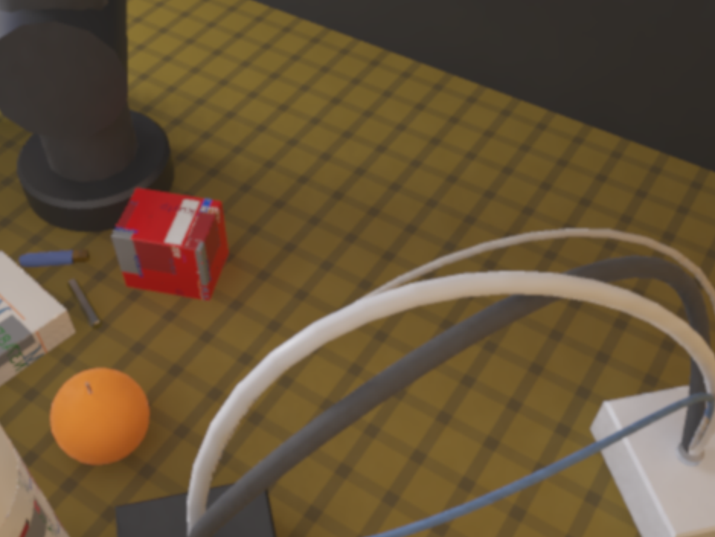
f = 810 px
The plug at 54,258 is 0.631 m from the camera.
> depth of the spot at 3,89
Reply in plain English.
The depth is 0.557 m.
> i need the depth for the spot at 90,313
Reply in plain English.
0.598 m.
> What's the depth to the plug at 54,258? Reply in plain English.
I'll go with the given 0.631 m.
